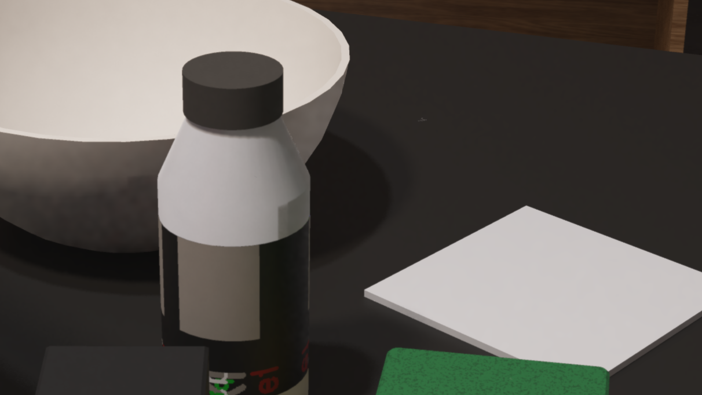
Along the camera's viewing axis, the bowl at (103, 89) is 77 centimetres out.
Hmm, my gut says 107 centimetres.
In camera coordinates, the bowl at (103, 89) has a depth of 77 centimetres.
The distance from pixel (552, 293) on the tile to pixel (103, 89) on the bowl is 22 centimetres.
